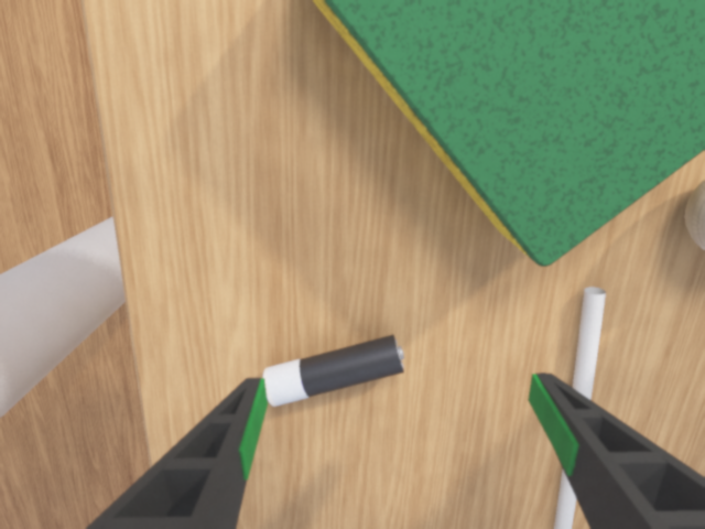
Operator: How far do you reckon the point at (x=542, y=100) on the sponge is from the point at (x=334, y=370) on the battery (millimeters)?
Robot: ~106 mm
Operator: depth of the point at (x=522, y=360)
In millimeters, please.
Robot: ~175 mm
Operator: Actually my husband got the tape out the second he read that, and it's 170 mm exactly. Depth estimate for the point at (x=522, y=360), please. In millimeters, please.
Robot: 170 mm
